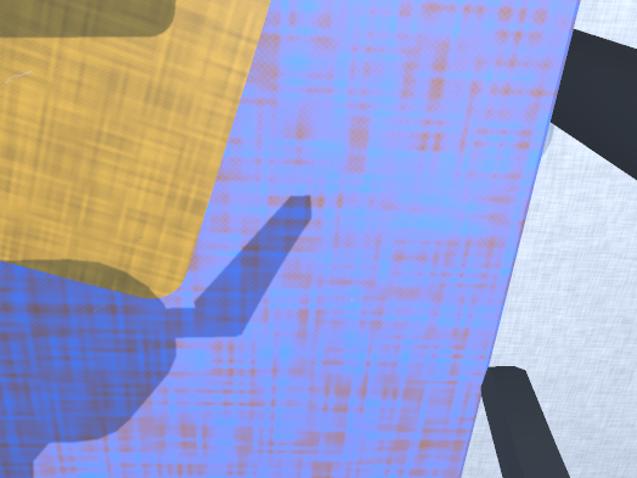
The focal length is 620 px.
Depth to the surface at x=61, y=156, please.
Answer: Around 185 mm
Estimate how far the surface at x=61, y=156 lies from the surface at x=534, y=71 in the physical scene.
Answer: Around 143 mm
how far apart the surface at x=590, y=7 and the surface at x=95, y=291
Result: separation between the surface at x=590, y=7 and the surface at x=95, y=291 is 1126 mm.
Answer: 1126 mm
